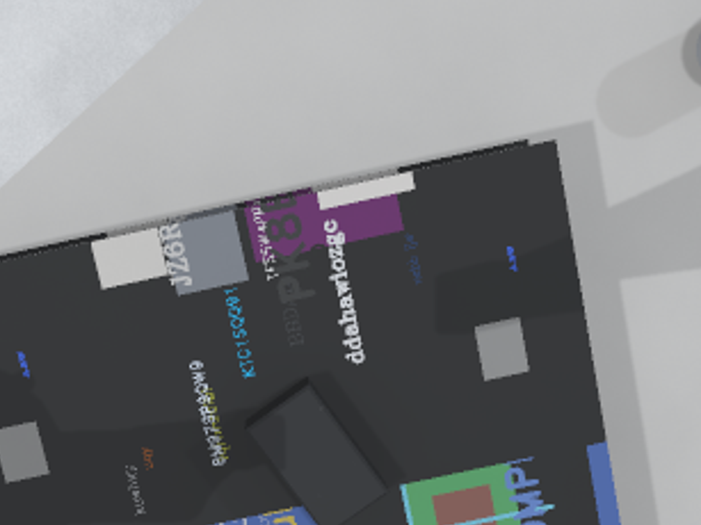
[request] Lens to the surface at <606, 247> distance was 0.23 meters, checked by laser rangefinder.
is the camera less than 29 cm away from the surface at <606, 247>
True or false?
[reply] True
